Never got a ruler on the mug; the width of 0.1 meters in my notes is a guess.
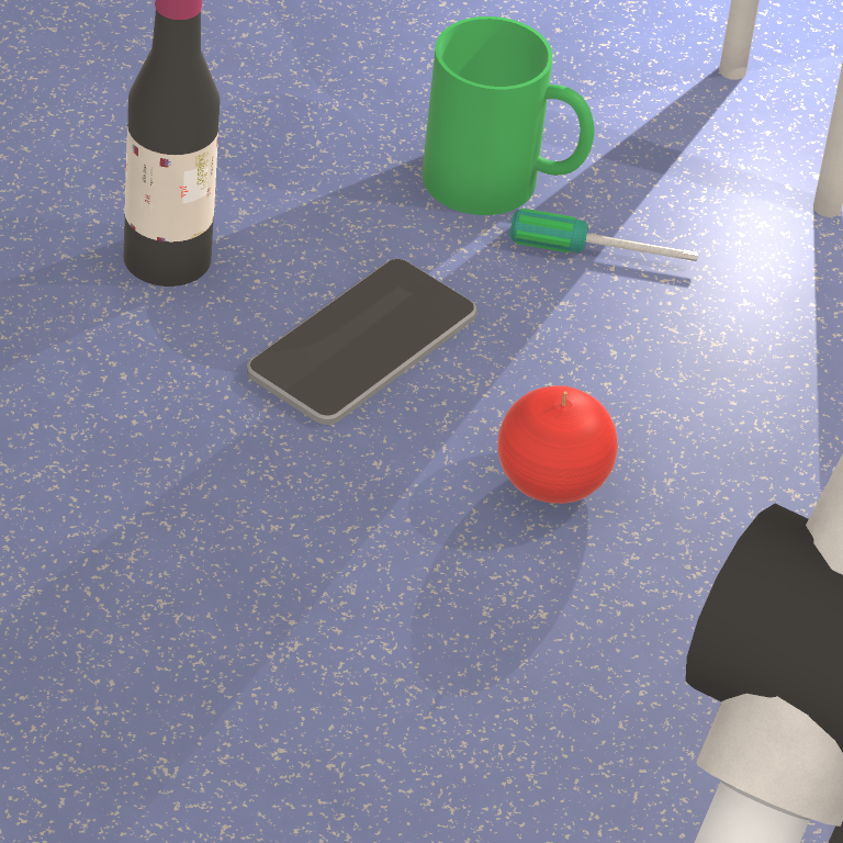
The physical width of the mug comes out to 0.11 meters.
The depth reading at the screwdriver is 2.48 meters.
